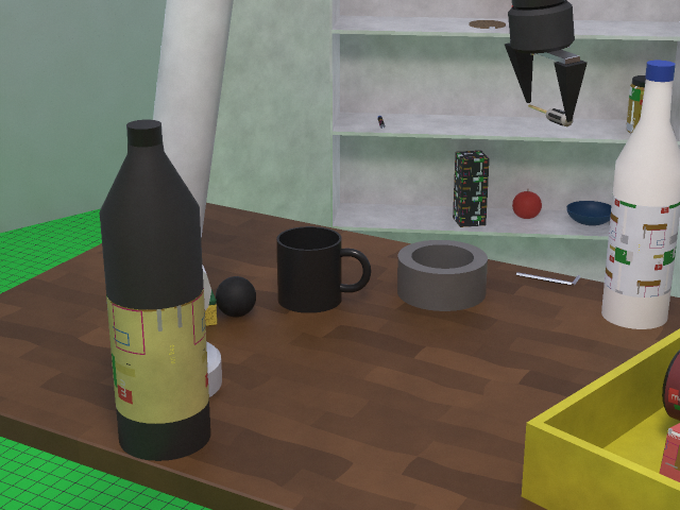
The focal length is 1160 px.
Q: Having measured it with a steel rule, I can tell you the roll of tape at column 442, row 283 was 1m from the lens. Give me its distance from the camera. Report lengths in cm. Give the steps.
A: Distance ≈ 100.0 cm (as stated)
No estimate is needed, so the answer is 100.0 cm.
